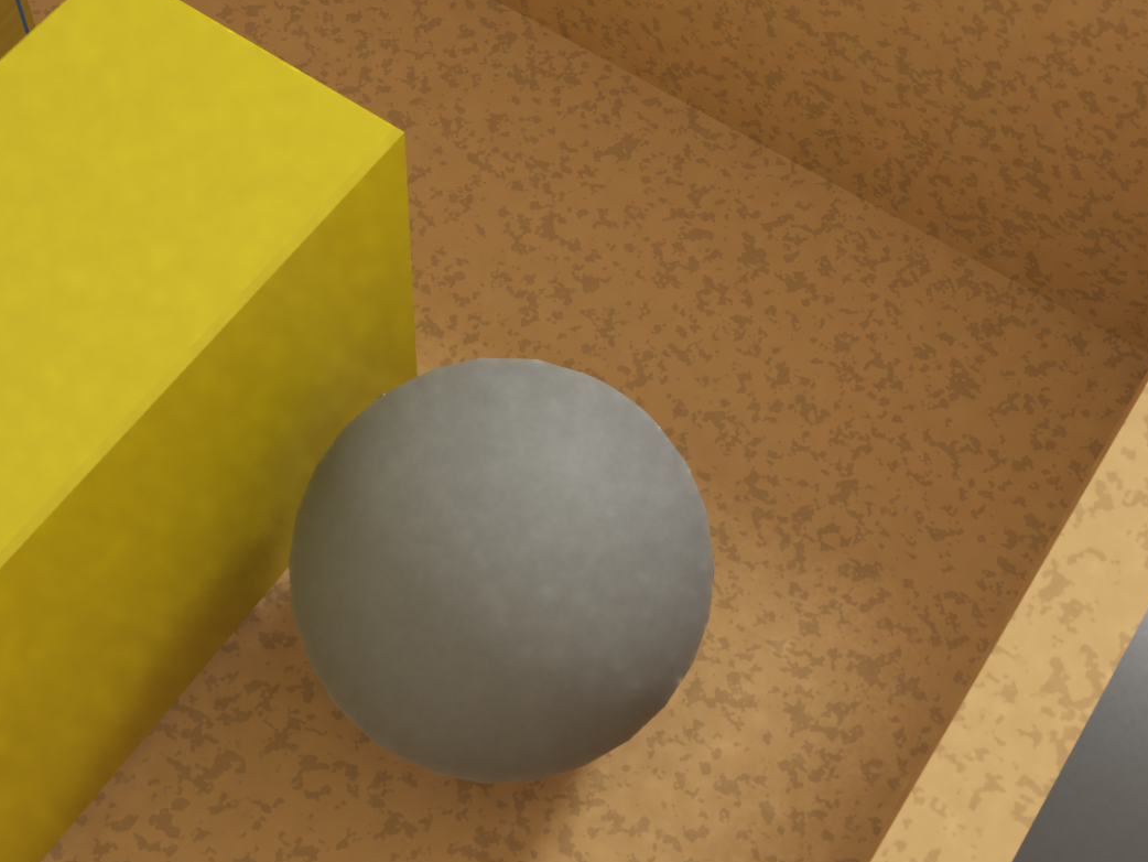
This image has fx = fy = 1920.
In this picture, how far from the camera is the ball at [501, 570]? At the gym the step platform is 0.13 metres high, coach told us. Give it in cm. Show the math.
Actual size ~ 5.1 cm
Edge pixels: (311, 666), (691, 476)
Size in pixels = sqrt((691 - 311)**2 + (666 - 476)**2) = 425 px
Distance from the camera = focal length * actual size / size in pixels = 1920 * 5.1 / 425 = 23.0 cm
